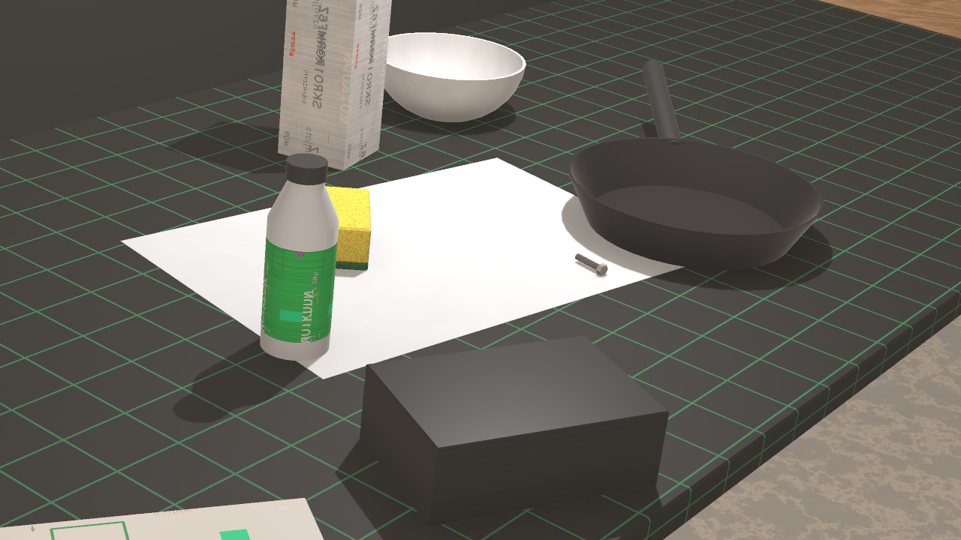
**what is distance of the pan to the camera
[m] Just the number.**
1.604

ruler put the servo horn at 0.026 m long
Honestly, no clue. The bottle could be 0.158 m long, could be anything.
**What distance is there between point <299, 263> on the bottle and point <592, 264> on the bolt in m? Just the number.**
0.33

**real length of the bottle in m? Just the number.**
0.155

